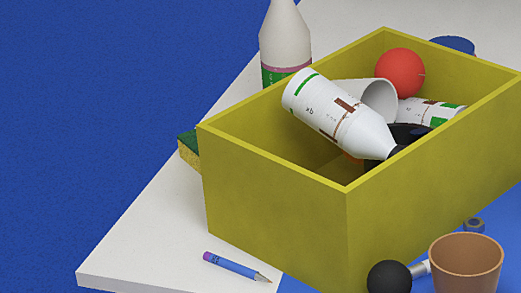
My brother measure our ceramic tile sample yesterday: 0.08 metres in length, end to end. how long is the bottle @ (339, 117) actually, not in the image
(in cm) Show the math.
Distance ≈ 146.4 cm
Edge pixels: (289, 82), (393, 154)
Size in pixels = √((393 - 289)² + (154 - 82)²) = 126 px
Focal length ≈ 1140 px
Real size = distance · size in pixels / focal length = 146.4 · 126 / 1140 = 16.2 cm
